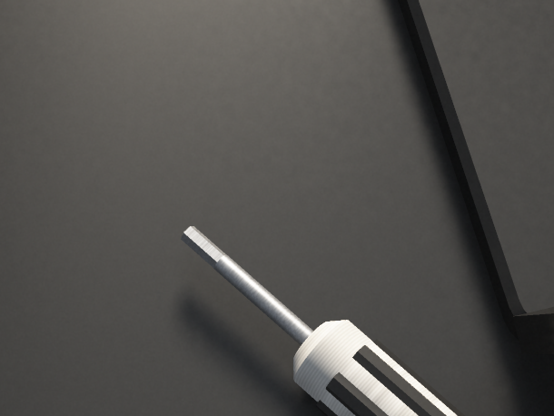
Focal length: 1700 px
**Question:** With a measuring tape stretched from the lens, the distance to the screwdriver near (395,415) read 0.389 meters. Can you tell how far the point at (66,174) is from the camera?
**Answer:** ~0.433 meters

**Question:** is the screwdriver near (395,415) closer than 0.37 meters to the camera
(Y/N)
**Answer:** N

